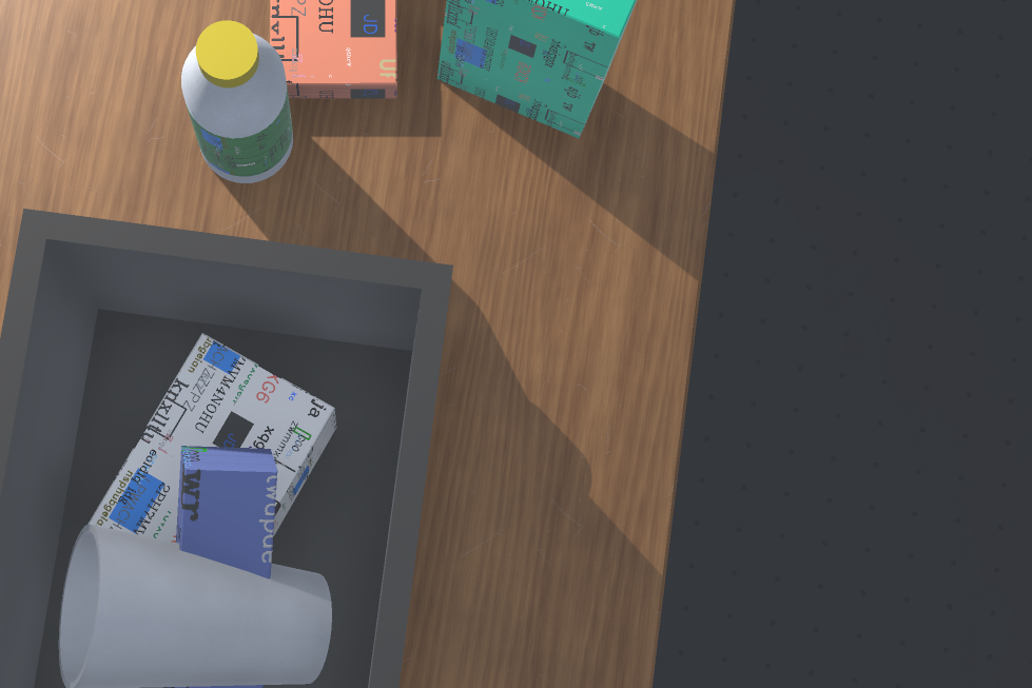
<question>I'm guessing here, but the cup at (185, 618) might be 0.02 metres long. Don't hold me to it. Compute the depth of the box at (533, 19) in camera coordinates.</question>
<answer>Around 0.887 metres</answer>
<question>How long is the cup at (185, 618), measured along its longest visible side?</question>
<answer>Around 0.13 metres</answer>
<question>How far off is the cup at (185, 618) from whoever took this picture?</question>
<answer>Around 0.824 metres</answer>
